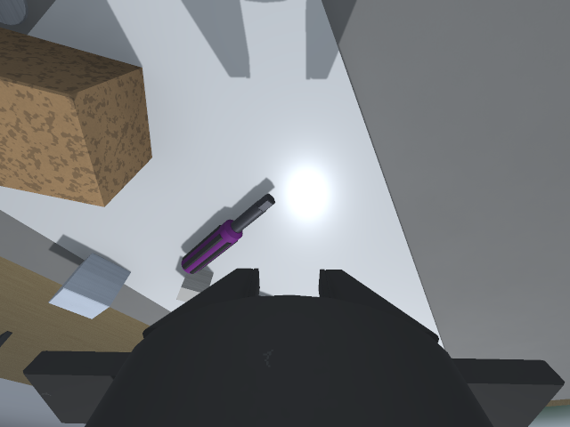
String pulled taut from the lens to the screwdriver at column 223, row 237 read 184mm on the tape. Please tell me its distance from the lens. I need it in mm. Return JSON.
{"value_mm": 184}

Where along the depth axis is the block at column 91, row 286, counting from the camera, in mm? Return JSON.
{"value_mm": 215}

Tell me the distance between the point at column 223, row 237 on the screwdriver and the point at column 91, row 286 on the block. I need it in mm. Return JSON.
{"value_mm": 139}

